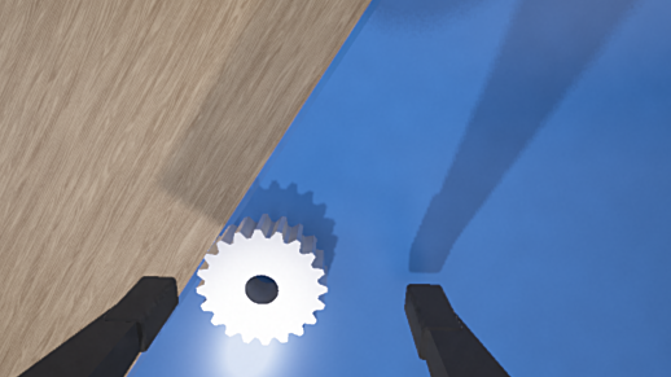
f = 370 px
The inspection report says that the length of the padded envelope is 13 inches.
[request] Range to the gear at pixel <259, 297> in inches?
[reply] The distance from the camera to the gear at pixel <259, 297> is 4.2 inches.
